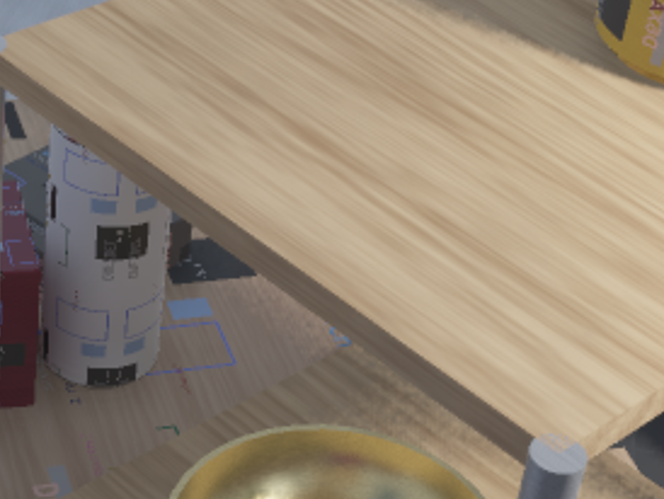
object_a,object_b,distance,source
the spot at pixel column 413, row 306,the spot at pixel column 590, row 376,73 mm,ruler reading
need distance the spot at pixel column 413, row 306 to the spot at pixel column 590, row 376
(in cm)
7.3 cm

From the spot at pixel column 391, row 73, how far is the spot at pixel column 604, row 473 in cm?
35.9 cm

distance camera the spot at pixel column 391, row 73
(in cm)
91.2 cm

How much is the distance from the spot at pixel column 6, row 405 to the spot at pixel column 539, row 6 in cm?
40.4 cm

